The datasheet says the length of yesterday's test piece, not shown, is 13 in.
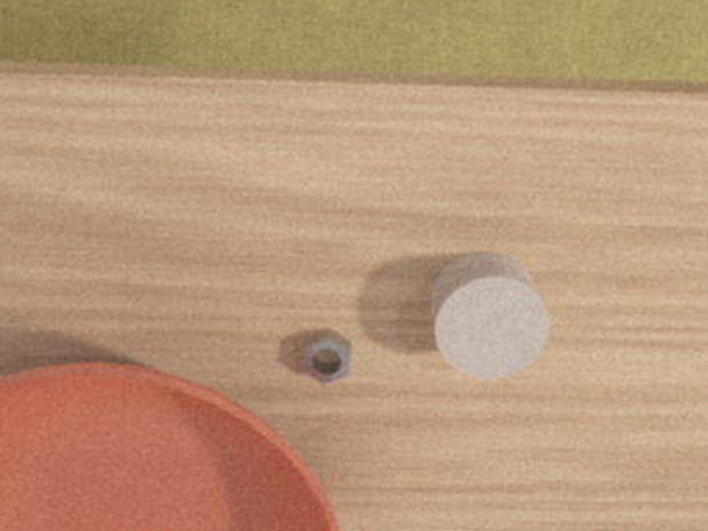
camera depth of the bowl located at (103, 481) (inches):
12
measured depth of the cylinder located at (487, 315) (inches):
10
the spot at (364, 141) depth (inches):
10
